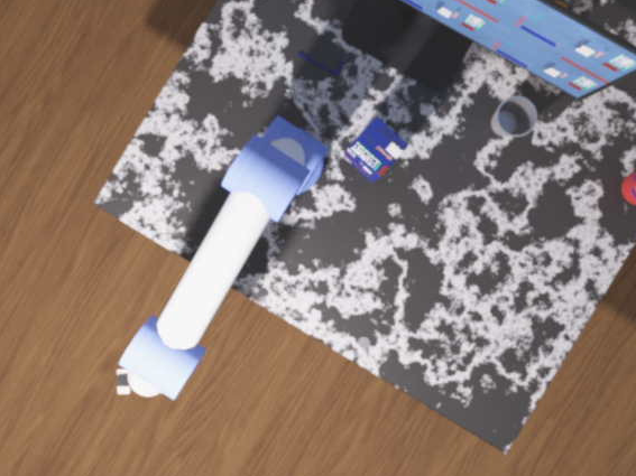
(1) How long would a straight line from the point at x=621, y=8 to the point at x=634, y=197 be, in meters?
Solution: 0.35 m.
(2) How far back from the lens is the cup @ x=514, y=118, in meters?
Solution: 1.91 m.
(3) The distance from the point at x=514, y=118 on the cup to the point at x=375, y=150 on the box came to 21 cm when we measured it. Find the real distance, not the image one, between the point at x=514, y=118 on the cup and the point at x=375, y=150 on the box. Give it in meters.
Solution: 0.21 m.
